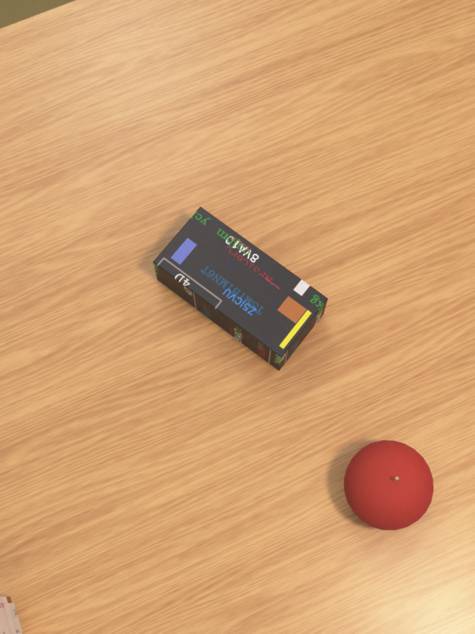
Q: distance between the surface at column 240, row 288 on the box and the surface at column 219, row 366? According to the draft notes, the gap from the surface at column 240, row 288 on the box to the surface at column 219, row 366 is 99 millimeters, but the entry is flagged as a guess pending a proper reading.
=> approx. 75 millimeters
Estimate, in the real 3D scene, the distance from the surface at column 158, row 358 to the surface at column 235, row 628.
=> approx. 233 millimeters
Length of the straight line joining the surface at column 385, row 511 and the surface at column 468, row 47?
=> approx. 465 millimeters
